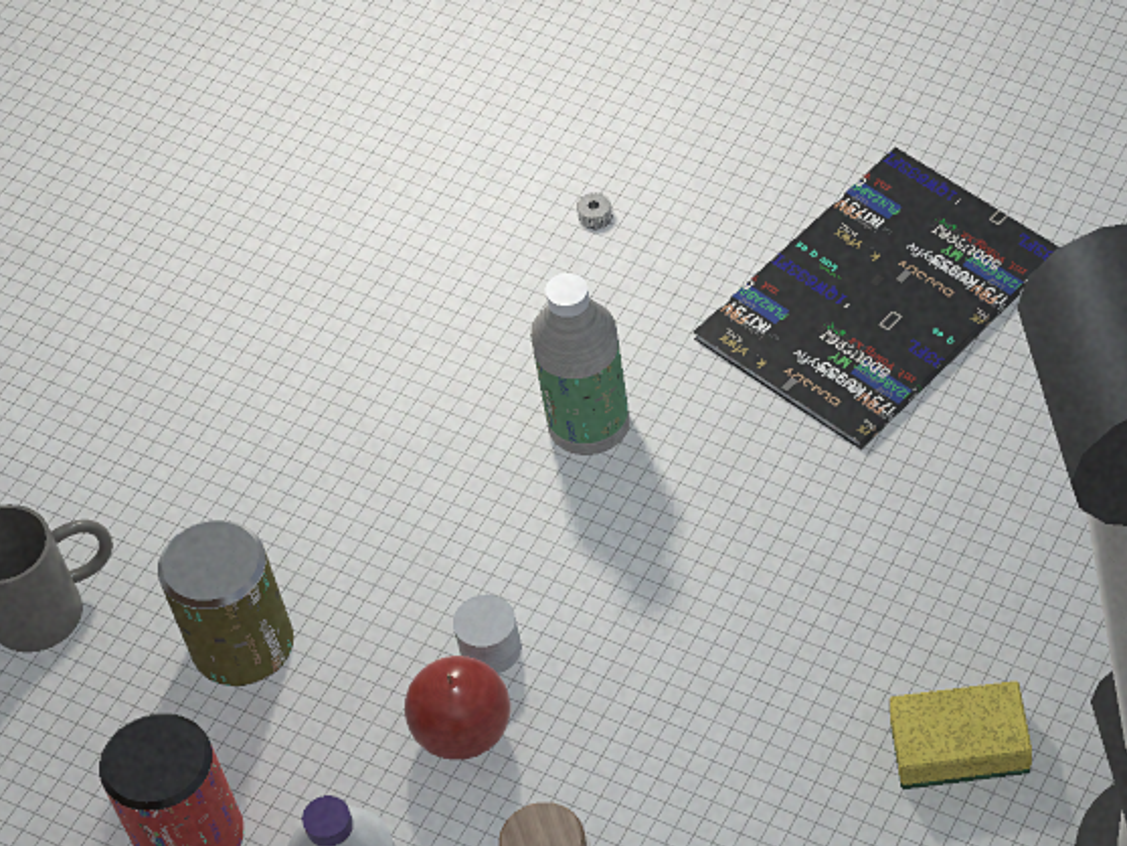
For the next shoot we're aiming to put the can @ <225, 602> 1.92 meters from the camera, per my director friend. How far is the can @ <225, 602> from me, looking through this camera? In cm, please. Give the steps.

True span ≈ 12.3 cm
Opposite edges: (198, 525), (254, 683)
Span in the image = sqrt((254 - 198)^2 + (683 - 525)^2) = 168 px
Focal length ≈ 2750 px
Distance = focal length * true span / span in the image = 2750 * 12.3 / 168 = 201.3 cm
